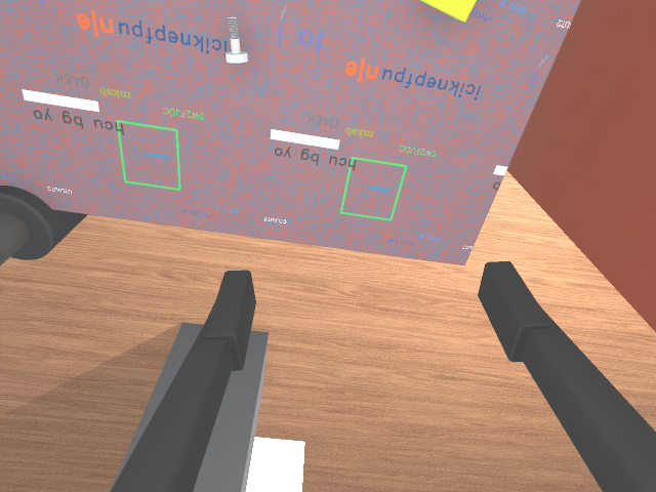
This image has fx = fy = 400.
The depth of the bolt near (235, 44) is 350 millimetres.
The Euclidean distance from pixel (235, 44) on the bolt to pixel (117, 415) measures 2240 millimetres.
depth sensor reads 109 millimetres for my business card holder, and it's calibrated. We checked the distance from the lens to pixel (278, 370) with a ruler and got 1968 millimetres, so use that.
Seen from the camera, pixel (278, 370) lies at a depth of 1968 millimetres.
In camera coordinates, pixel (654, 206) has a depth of 525 millimetres.
